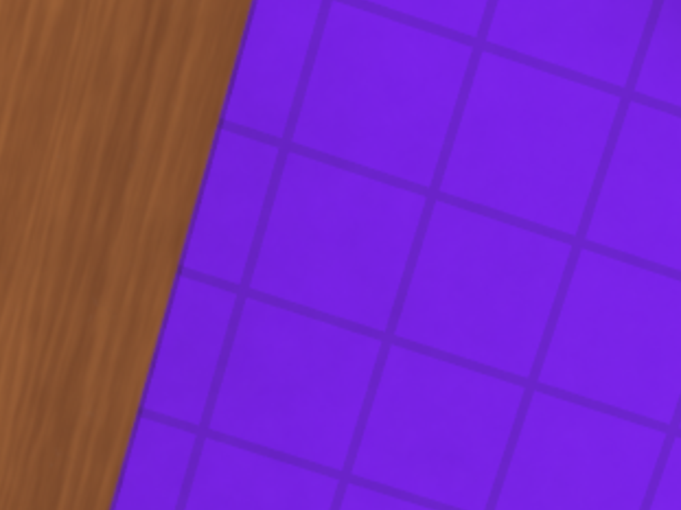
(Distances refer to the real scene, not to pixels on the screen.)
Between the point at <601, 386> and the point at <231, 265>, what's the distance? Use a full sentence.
The Euclidean distance from the point at <601, 386> to the point at <231, 265> measures 106 millimetres.
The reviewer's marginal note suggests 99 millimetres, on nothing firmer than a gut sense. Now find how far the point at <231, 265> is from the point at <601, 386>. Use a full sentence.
The segment joining the point at <601, 386> and the point at <231, 265> has a length of 106 millimetres.
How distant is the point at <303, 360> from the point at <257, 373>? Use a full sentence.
Between the point at <257, 373> and the point at <303, 360>, the distance is 13 millimetres.
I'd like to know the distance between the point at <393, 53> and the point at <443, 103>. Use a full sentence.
The point at <393, 53> and the point at <443, 103> are 18 millimetres apart.
